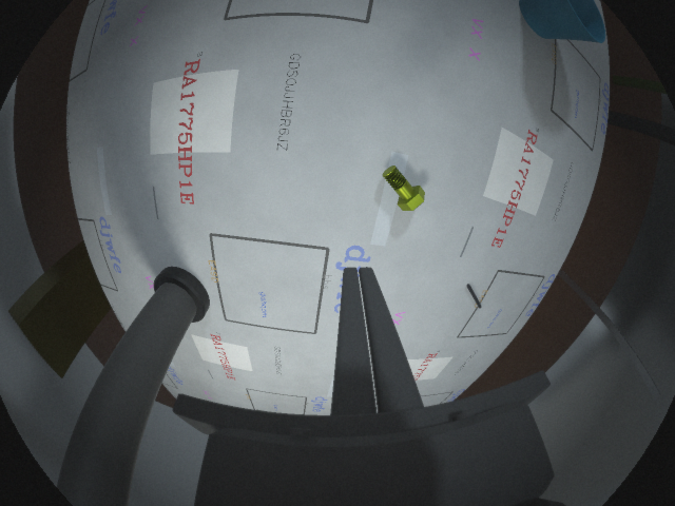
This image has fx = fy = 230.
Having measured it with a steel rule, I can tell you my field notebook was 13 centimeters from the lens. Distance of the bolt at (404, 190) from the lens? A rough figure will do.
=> about 19 centimeters
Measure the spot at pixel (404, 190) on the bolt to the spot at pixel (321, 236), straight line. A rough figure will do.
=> about 10 centimeters
